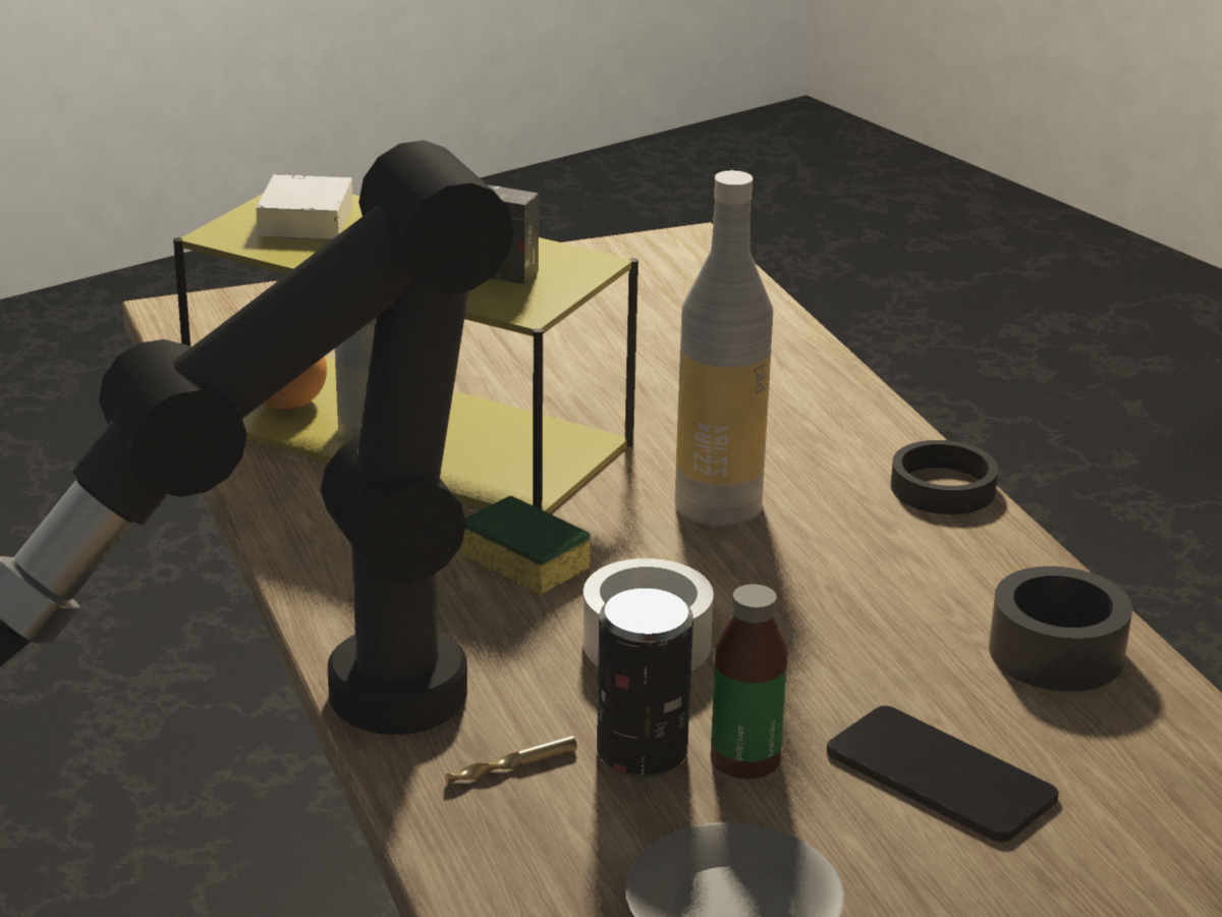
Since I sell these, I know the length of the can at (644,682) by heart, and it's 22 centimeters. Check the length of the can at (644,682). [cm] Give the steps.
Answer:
Physical size = 22.0 cm (from the question)
There's nothing to calculate: the length is 22.0 cm.
